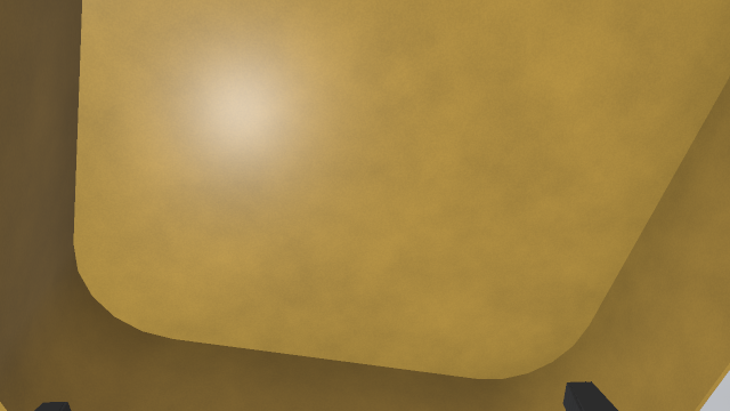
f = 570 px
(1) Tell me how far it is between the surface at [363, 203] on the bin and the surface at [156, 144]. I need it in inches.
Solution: 3.8
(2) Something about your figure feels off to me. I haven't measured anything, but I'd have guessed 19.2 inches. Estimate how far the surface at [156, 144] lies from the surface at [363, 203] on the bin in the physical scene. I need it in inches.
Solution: 3.8
